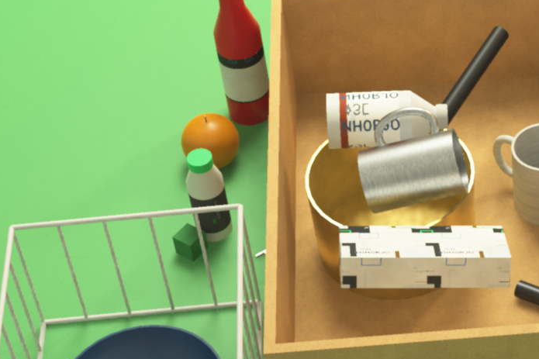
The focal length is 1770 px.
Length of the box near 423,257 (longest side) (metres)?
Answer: 0.19 m
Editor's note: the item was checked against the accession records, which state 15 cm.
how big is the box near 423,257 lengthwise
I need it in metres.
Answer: 0.15 m
